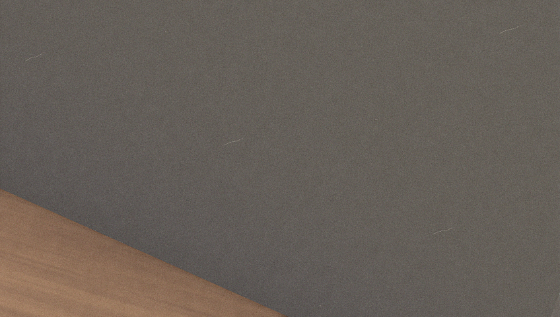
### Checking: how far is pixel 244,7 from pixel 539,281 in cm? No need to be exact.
16

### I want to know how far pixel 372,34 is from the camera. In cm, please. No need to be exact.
72

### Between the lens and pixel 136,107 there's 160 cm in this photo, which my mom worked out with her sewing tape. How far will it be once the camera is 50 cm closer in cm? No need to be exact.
110

